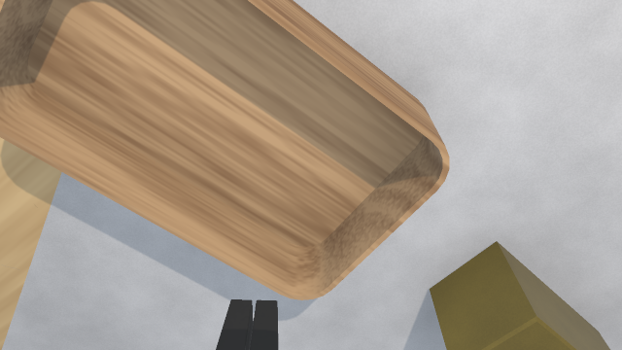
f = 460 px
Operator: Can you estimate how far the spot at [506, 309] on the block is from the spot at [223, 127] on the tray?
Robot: It's about 15 centimetres.
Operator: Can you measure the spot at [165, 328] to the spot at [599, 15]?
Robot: About 26.9 centimetres.
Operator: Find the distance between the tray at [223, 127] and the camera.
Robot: It's roughly 20.5 centimetres from the lens.
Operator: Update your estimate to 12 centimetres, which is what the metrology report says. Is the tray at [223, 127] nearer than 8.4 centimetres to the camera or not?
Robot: no
